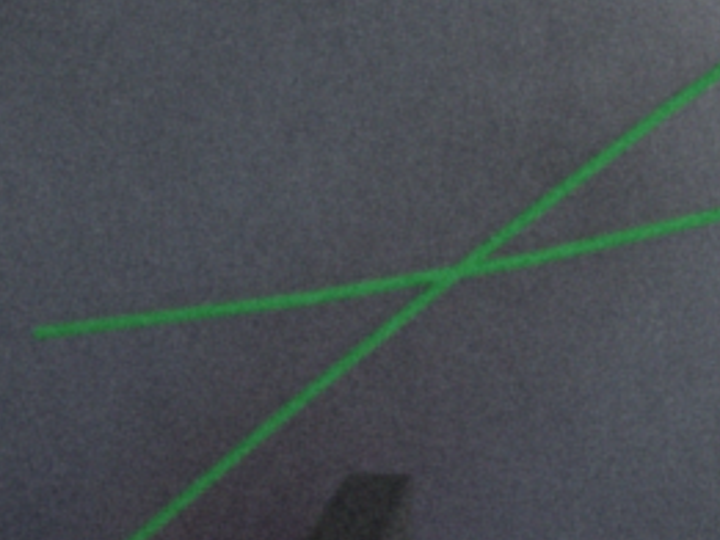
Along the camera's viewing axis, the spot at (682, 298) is 0.262 meters out.
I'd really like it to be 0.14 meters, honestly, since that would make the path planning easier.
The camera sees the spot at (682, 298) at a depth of 0.262 meters.
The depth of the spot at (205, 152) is 0.285 meters.
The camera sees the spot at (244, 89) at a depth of 0.278 meters.
